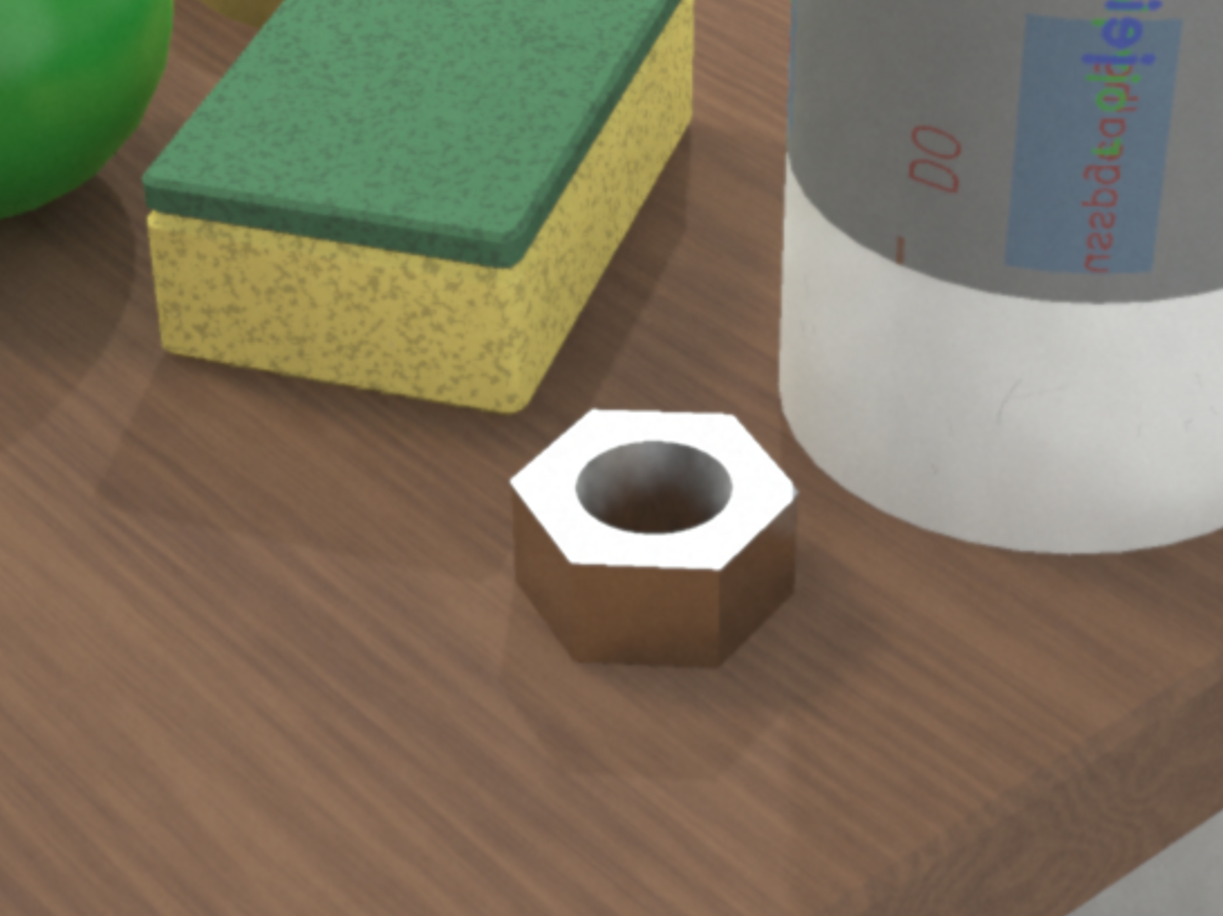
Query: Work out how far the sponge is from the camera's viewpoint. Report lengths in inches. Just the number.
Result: 17.2
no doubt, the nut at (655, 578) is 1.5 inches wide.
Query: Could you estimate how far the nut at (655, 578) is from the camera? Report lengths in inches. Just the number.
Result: 16.1
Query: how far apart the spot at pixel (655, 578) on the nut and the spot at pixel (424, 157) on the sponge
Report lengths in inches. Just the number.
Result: 3.4
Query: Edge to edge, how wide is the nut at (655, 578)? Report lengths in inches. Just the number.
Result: 1.5
